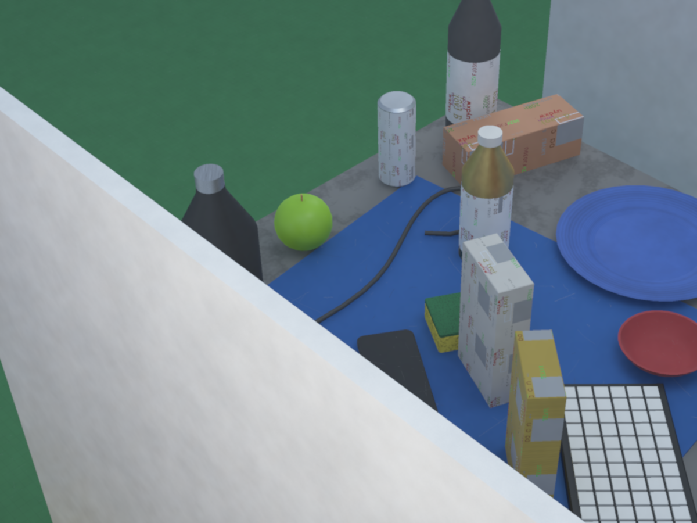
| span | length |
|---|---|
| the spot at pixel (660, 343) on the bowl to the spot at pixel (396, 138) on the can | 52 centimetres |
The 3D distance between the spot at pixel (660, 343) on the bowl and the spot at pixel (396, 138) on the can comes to 52 centimetres.
